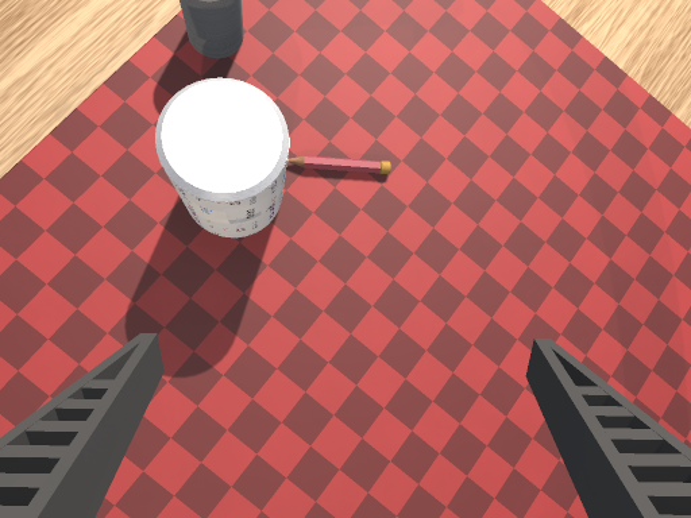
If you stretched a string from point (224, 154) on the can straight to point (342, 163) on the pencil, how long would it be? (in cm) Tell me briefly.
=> 13 cm or so.
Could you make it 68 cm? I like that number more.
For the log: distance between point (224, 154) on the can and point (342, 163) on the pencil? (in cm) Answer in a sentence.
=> I get 13 cm.
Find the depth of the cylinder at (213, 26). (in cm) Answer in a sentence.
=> I'd say 36 cm.
